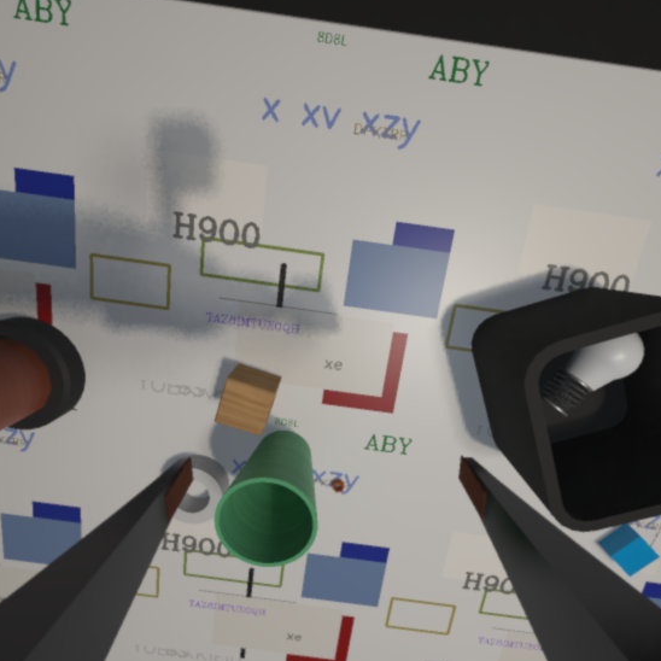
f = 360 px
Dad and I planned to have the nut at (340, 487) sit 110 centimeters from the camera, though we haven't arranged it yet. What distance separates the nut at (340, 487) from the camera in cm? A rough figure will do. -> around 31 centimeters
